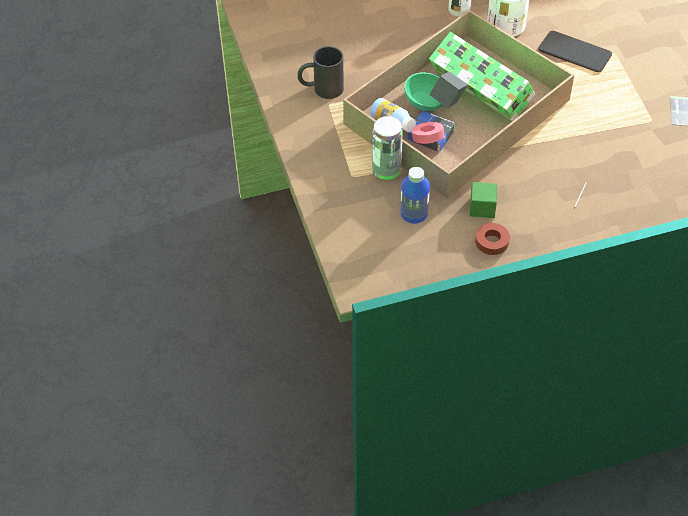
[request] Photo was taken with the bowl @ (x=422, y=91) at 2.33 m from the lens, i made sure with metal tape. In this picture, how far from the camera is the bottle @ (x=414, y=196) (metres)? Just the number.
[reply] 2.1
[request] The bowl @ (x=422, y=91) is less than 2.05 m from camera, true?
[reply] nope
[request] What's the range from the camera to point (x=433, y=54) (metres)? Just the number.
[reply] 2.33
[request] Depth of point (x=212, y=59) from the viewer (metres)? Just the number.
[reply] 3.36
